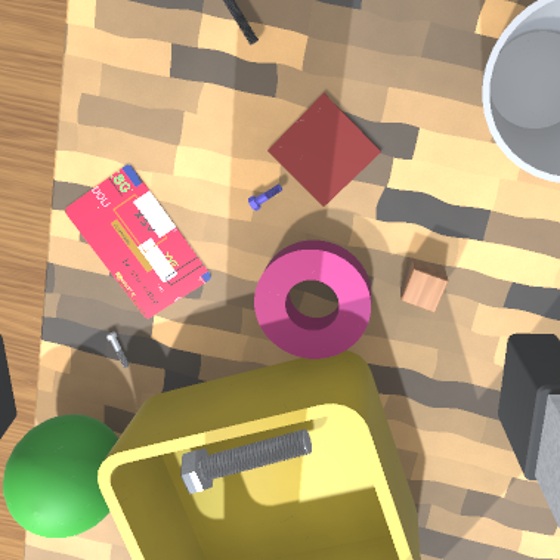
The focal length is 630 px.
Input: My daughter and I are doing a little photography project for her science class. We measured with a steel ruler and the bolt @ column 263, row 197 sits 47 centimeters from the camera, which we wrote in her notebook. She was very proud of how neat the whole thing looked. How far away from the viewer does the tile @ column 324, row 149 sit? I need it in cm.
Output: about 45.6 centimeters
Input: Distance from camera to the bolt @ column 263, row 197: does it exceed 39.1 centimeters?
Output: yep
